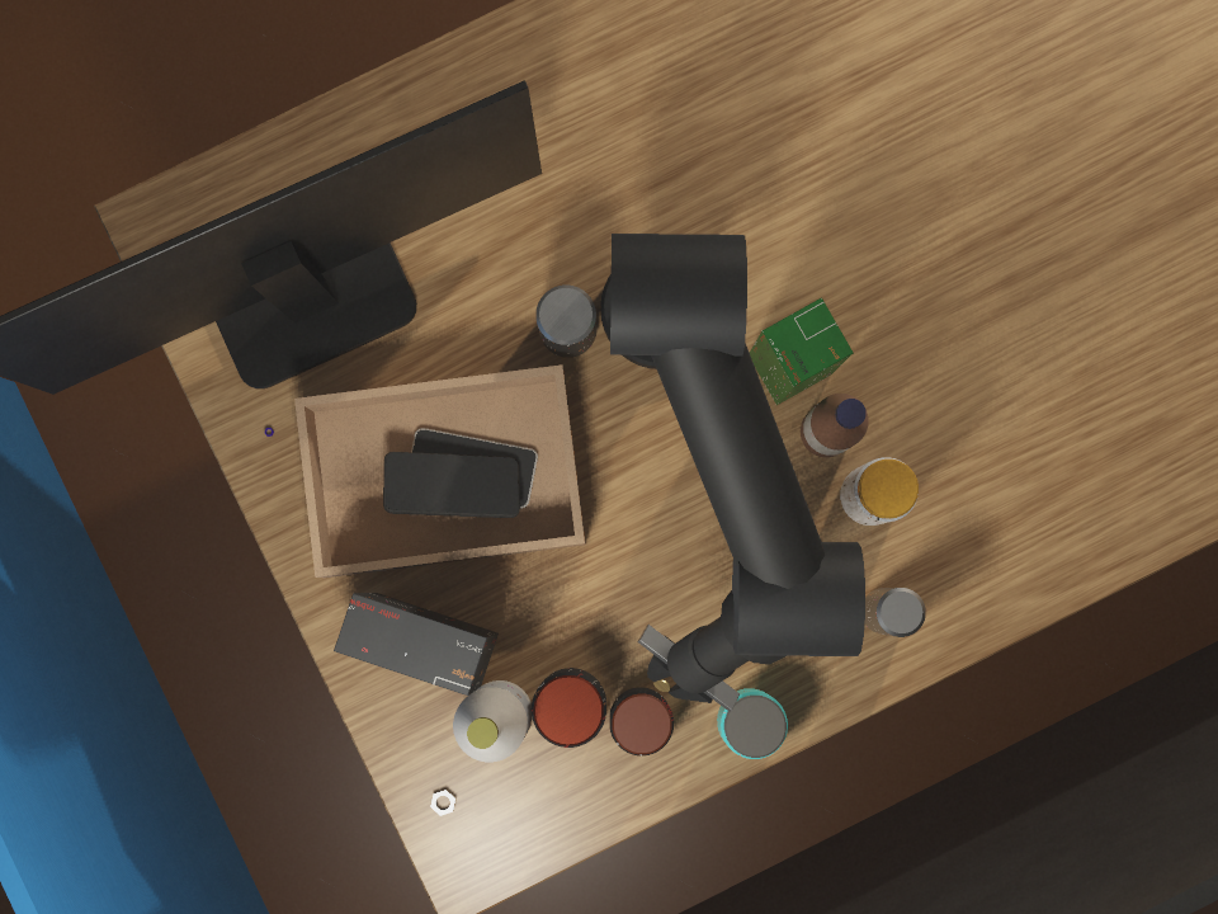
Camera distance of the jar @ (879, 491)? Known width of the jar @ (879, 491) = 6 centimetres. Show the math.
Actual size = 6.0 cm (from the question)
Opposite edges: (869, 462), (889, 521)
Apparent size = sqrt((889 - 869)^2 + (521 - 462)^2) = 62 px
Focal length ≈ 1920 px
Depth = focal length * actual size / apparent size = 1920 * 6.0 / 62 = 185.8 cm
